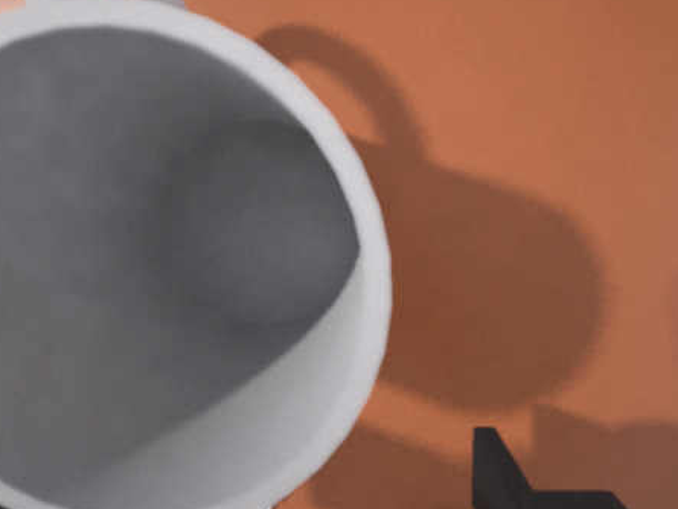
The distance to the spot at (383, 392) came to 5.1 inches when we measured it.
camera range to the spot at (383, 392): 5.1 inches
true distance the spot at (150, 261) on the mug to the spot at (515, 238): 3.6 inches
